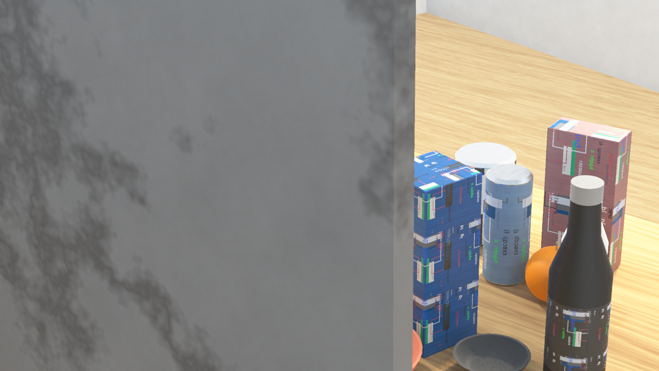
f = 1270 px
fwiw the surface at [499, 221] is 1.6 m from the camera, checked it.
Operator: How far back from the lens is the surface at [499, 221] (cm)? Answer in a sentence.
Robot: The distance between the lens and the surface at [499, 221] is 160 centimetres.
